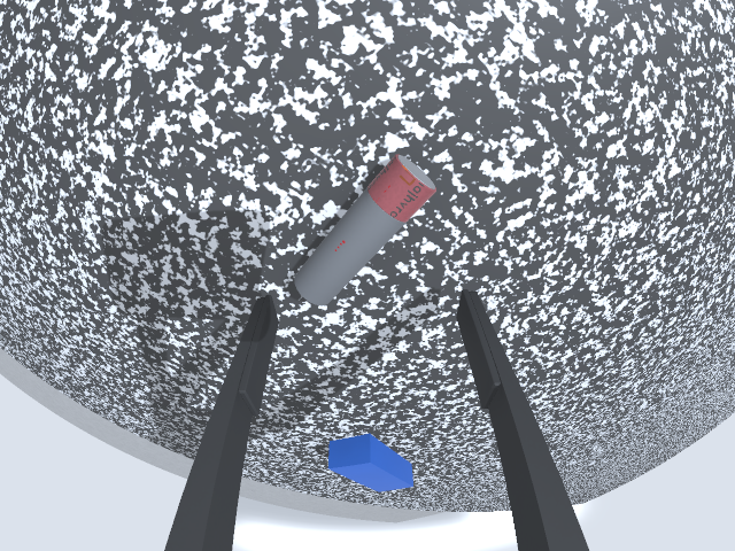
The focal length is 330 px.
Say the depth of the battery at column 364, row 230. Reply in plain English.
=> Along the camera's viewing axis, the battery at column 364, row 230 is 0.084 meters out.
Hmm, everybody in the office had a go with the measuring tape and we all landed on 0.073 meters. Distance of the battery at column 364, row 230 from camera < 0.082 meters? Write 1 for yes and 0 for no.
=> 1
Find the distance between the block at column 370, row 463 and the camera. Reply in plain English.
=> The camera is separated from the block at column 370, row 463 by 0.153 meters.
